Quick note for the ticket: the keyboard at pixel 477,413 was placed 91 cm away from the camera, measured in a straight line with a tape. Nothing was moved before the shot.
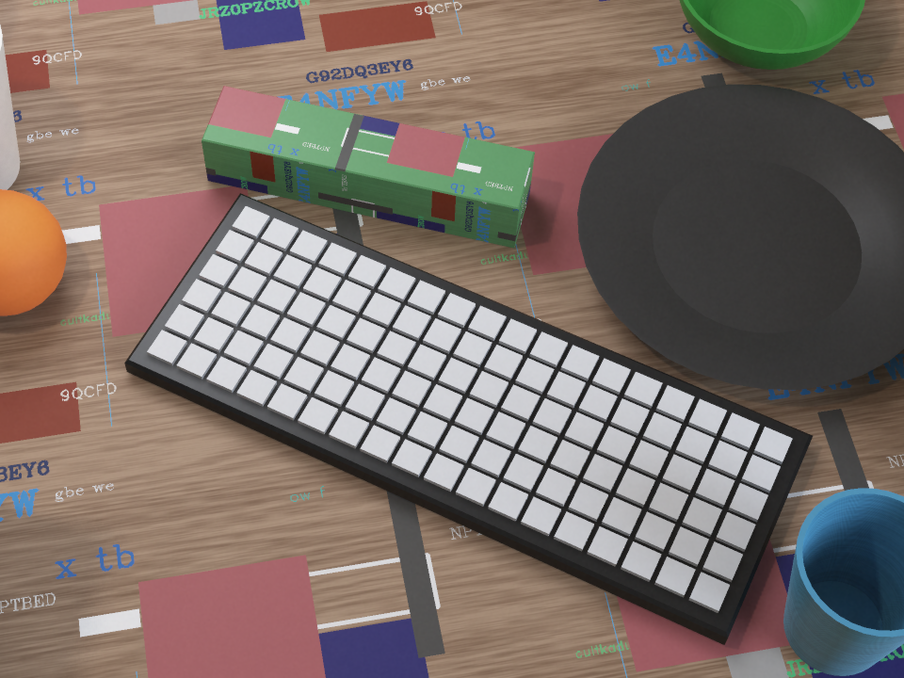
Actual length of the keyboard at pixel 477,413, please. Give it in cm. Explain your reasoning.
Distance from the camera = 91.0 cm (from the question)
Opposite edges: (175, 289), (768, 540)
Size in the image = sqrt((768 - 175)^2 + (540 - 289)^2) = 644 px
Focal length: about 1660 px
Actual size = distance from the camera * size in the image / focal length = 91.0 * 644 / 1660 = 35.3 cm
